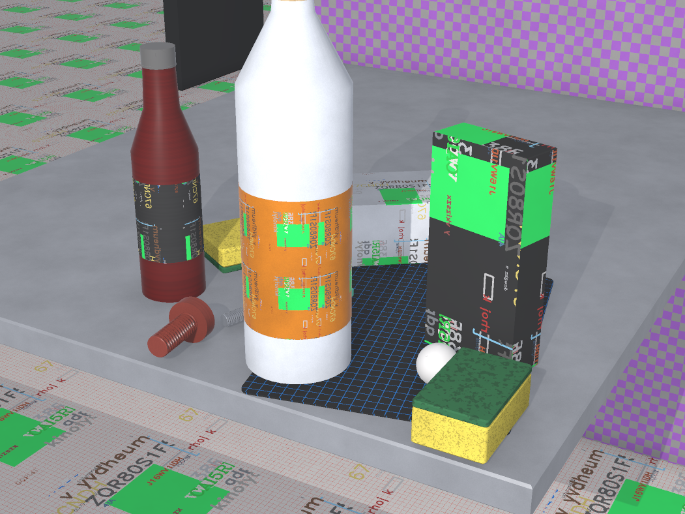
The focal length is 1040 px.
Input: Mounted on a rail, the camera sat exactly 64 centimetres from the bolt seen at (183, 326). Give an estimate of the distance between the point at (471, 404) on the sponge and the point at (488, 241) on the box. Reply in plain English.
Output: The segment joining the point at (471, 404) on the sponge and the point at (488, 241) on the box has a length of 10 centimetres.
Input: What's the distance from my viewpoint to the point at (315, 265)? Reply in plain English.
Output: The camera sees the point at (315, 265) at a depth of 58 centimetres.
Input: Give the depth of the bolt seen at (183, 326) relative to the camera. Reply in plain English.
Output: The depth of the bolt seen at (183, 326) is 64 centimetres.
